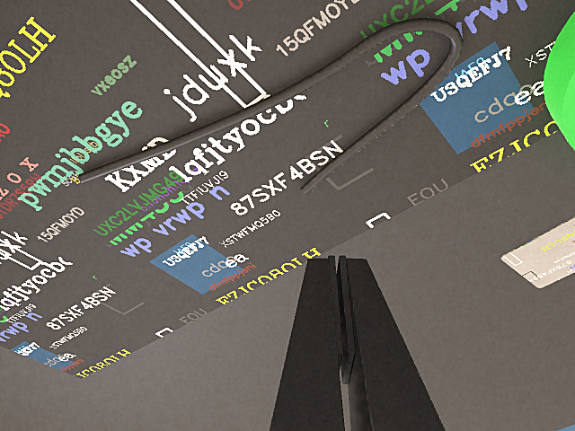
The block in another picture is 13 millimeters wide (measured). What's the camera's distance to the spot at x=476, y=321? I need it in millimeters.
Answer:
405 mm
